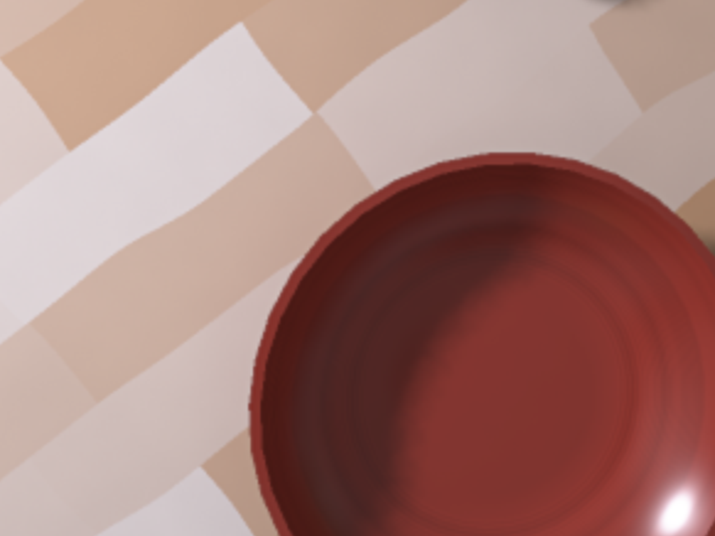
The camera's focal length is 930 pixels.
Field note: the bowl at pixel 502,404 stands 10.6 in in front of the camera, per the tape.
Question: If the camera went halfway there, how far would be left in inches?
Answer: 5.3

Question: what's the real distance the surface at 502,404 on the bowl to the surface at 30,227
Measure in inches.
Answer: 5.6

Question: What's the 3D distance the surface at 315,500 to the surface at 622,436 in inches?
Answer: 3.7

